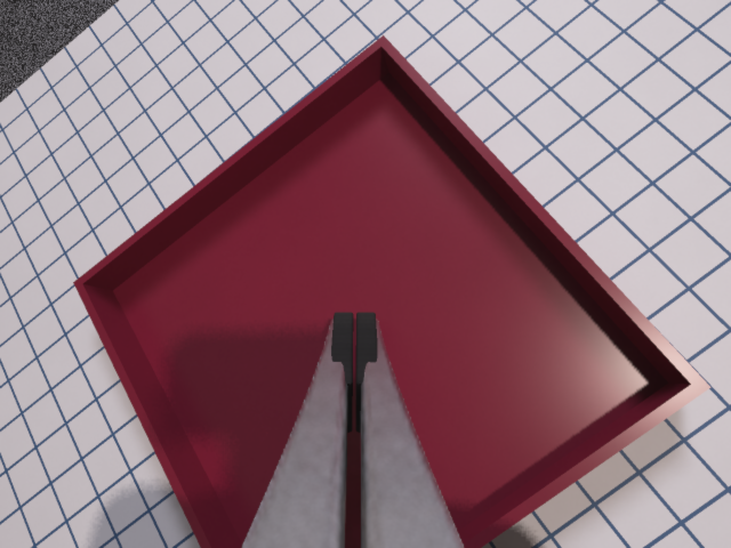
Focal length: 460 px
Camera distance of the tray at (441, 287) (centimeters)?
15.3cm from the camera.
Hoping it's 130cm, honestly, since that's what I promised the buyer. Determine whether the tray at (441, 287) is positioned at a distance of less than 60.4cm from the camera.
yep
